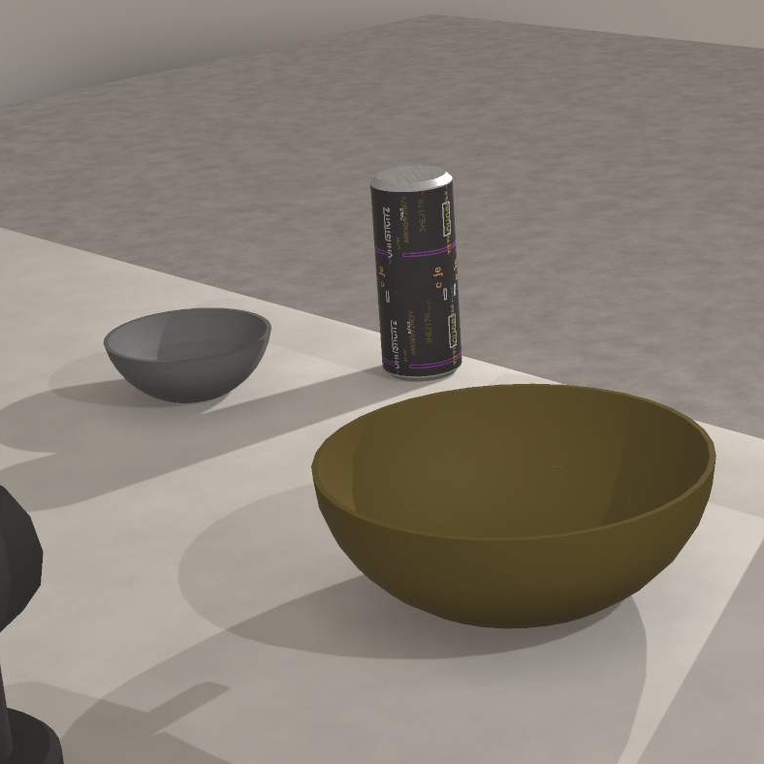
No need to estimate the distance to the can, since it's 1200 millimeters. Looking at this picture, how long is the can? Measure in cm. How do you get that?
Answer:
Distance ≈ 120.0 cm (from the question)
Endpoints: (410, 165), (421, 380)
Span in the image = √((421 − 410)² + (380 − 165)²) = 215 px
Focal length ≈ 1840 px
Real span = distance × span in the image ÷ focal length = 120.0 × 215 ÷ 1840 = 14.0 cm
